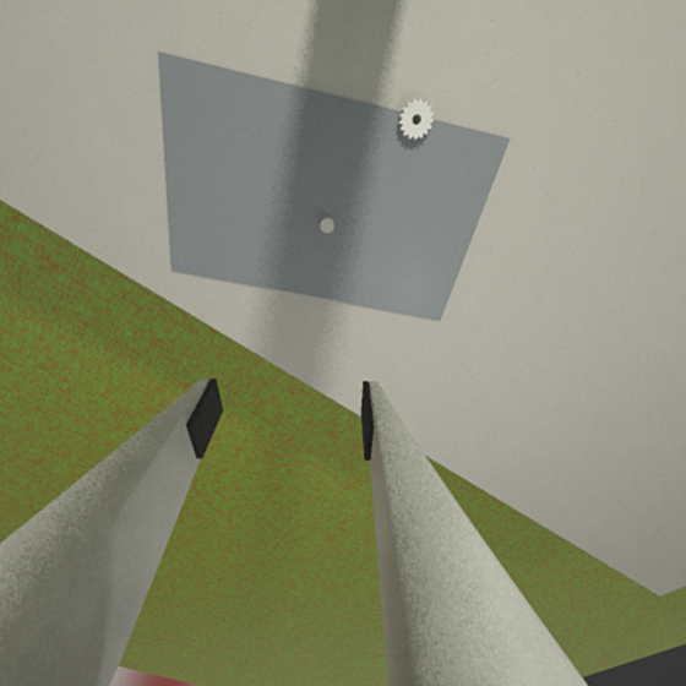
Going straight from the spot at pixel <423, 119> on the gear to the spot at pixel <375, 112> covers 48 millimetres.
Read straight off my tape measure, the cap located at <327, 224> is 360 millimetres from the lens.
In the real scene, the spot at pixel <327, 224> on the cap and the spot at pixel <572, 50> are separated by 270 millimetres, point to point.
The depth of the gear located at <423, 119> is 314 millimetres.
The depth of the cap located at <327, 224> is 360 millimetres.
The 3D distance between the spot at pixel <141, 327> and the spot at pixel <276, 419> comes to 676 millimetres.
